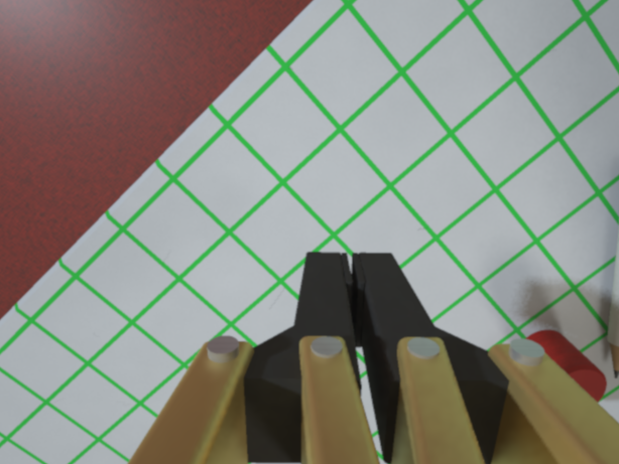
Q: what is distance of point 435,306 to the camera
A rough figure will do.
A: 7 in
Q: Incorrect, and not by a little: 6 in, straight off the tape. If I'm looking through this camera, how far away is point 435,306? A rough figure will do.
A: 6 in
